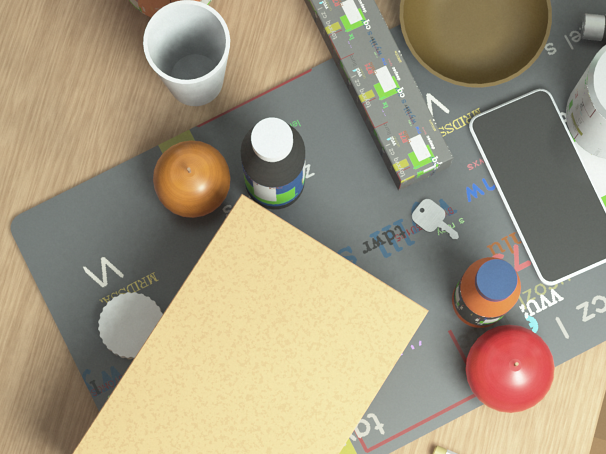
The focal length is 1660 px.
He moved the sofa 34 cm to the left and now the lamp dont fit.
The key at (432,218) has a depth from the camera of 134 cm.
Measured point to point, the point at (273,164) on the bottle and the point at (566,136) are 27 cm apart.
